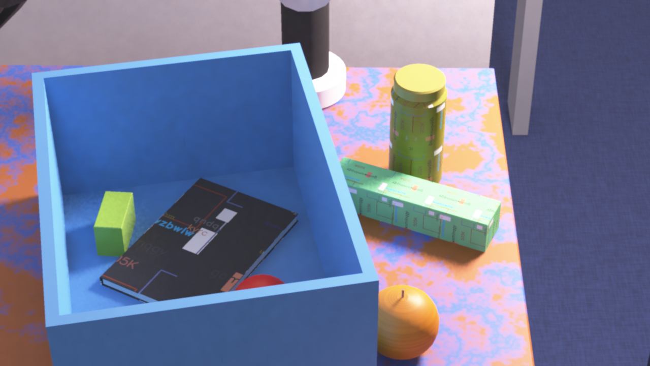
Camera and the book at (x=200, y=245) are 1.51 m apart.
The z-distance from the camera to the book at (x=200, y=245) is 1.51 m.
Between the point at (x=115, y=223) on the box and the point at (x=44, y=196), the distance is 0.17 m.
